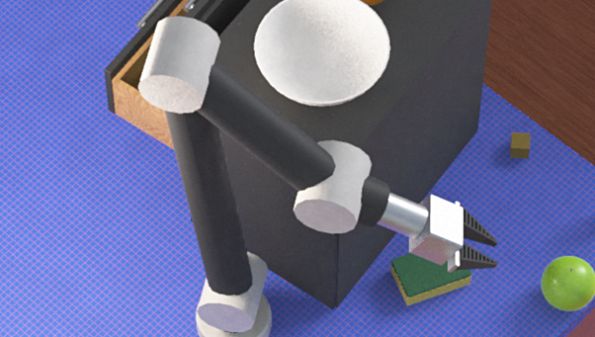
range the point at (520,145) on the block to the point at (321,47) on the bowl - 0.5 meters
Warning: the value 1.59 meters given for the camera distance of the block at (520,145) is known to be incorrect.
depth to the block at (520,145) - 4.24 meters
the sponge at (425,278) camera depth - 4.12 meters
